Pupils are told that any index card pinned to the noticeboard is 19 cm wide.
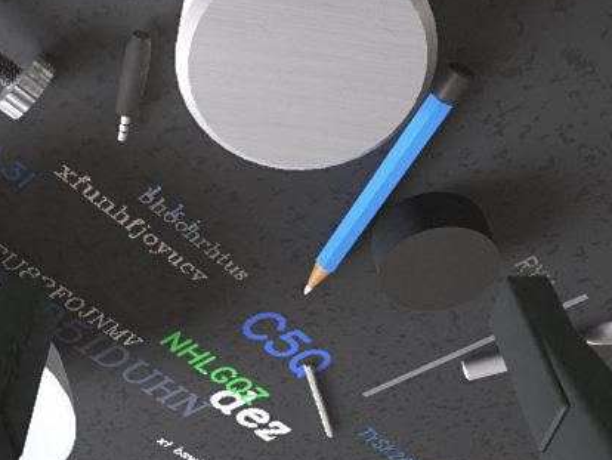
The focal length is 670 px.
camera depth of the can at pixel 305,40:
21 cm
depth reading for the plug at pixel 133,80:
24 cm
